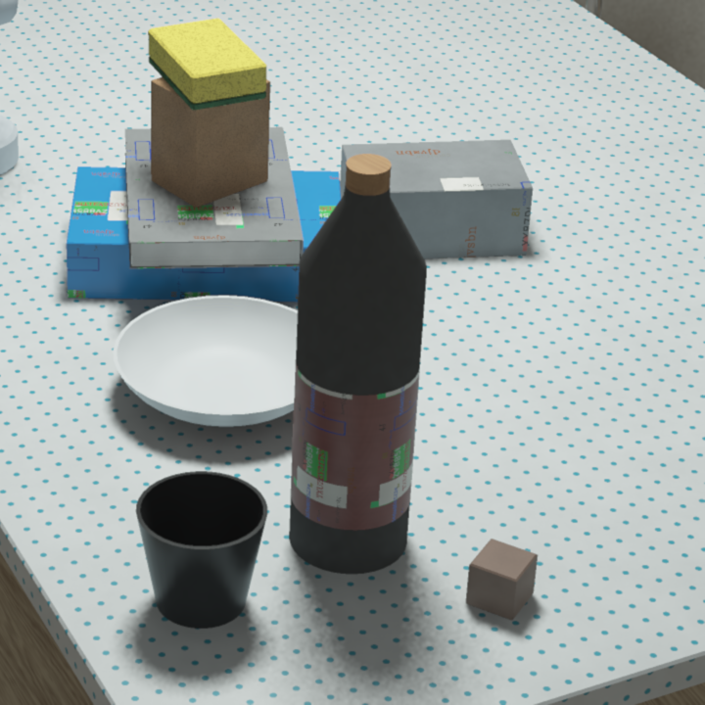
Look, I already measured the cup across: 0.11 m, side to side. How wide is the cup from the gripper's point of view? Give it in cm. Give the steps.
Actual size = 11.0 cm (your figure)
No estimate is needed, so the answer is 11.0 cm.
